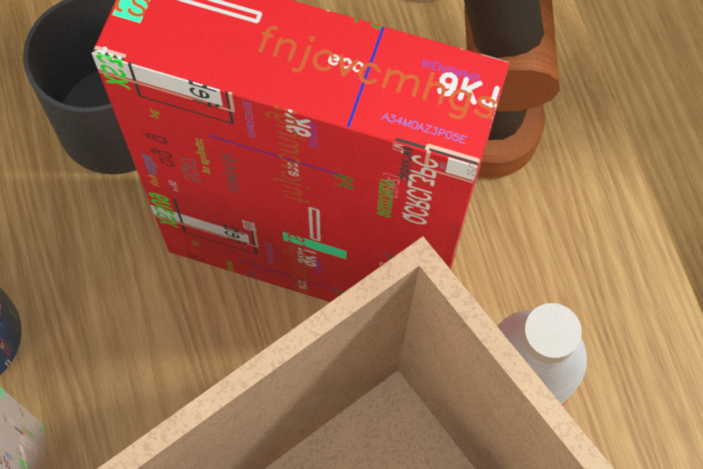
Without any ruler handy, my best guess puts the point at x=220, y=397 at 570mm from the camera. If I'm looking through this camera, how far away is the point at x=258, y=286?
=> 831mm
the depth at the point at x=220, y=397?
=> 580mm
